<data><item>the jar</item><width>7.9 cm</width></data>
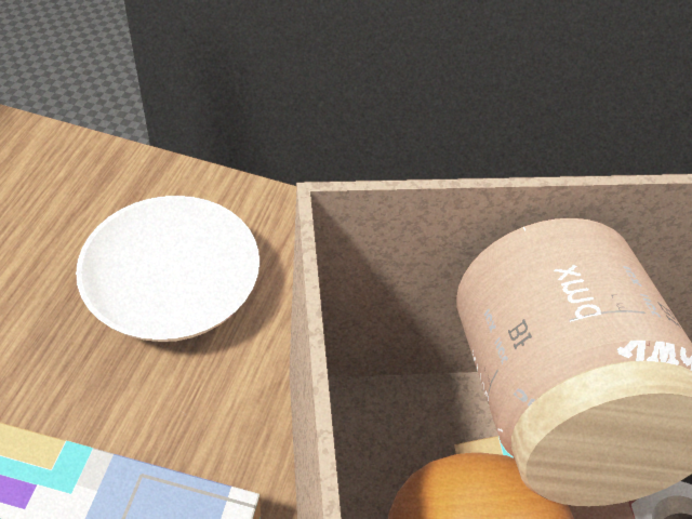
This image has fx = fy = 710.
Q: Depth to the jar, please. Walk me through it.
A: Actual size ≈ 7.9 cm (from the question)
Edge pixels: (486, 397), (680, 326)
Size in pixels = √((680 - 486)² + (397 - 326)²) = 207 px
Depth = focal length × actual size / size in pixels = 710 × 7.9 / 207 = 27.1 cm
